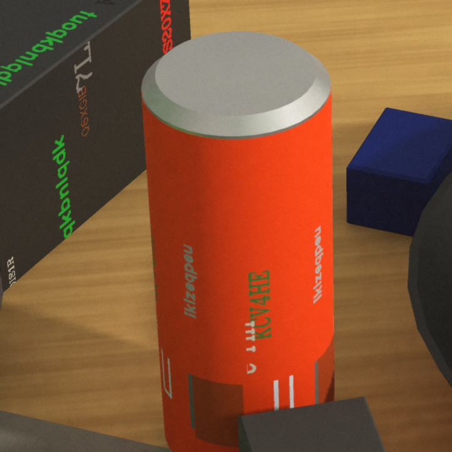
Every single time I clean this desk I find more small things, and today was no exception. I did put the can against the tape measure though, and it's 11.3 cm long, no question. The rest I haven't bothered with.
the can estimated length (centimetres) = 11.3
